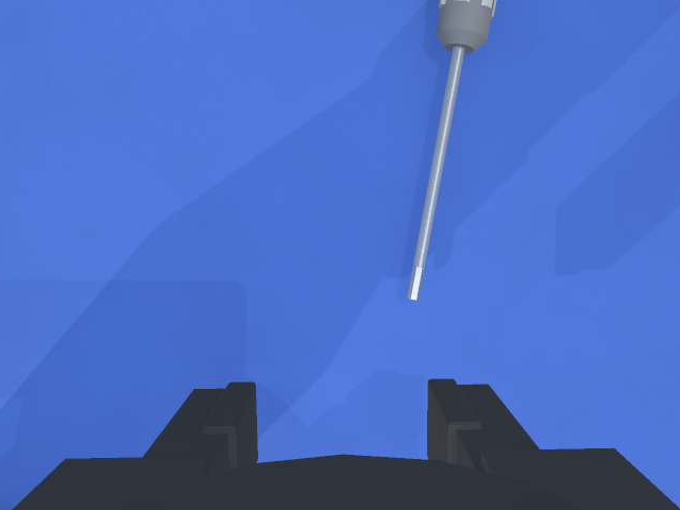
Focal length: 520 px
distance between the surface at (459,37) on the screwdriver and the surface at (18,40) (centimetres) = 12.7
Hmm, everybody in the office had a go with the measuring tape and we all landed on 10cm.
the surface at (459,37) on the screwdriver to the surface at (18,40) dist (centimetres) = 10
